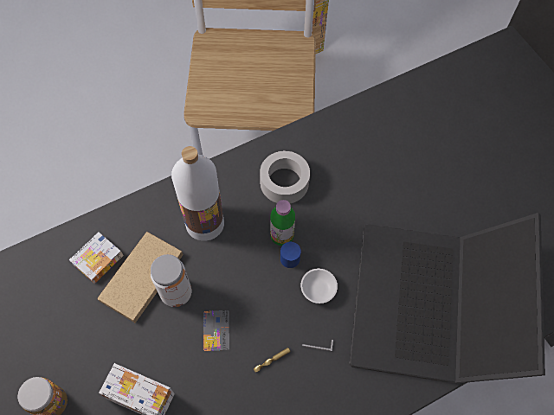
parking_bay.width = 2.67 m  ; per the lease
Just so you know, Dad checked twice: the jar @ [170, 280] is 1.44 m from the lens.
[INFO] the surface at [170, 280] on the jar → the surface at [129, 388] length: 0.25 m
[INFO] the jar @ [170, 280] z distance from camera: 1.44 m
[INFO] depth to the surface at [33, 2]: 3.41 m
